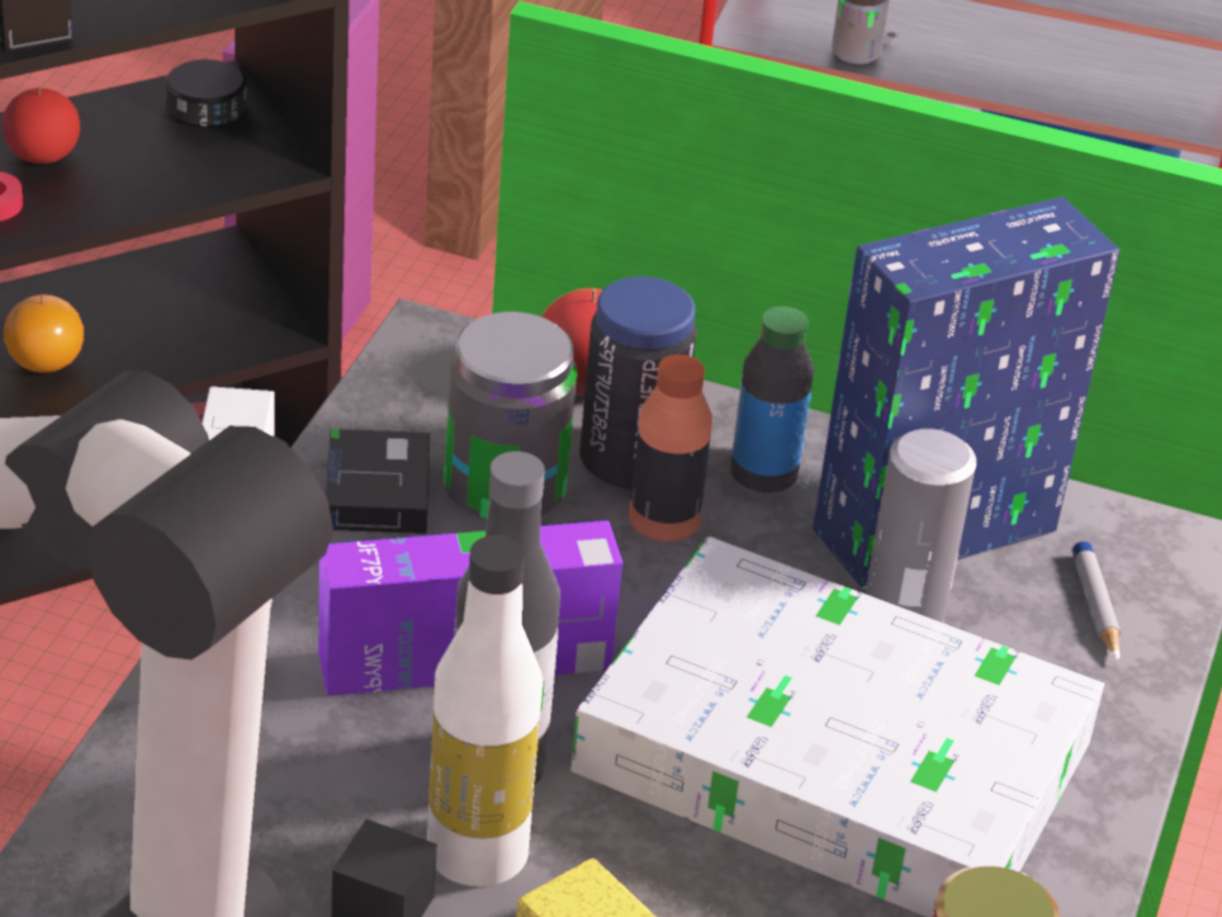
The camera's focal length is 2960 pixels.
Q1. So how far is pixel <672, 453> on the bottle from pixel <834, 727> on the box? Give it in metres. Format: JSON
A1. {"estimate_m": 0.24}

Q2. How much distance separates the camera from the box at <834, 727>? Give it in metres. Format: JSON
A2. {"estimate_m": 1.76}

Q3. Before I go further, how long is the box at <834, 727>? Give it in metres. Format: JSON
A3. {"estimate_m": 0.27}

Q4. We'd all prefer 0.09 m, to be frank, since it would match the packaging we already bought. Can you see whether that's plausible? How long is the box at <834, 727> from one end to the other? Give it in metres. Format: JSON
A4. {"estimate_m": 0.27}

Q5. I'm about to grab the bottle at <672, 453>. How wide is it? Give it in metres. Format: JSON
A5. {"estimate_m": 0.05}

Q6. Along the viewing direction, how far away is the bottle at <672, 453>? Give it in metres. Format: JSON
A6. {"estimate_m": 1.92}

